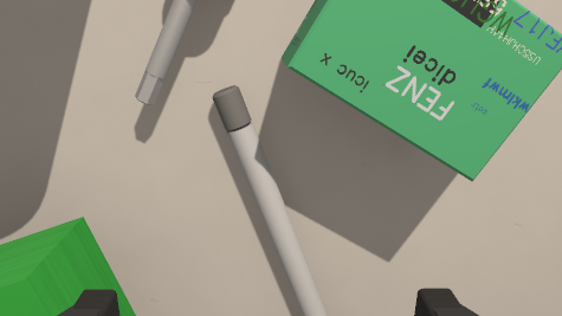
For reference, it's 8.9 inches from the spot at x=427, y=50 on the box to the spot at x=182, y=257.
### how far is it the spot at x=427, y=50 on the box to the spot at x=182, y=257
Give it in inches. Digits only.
8.9

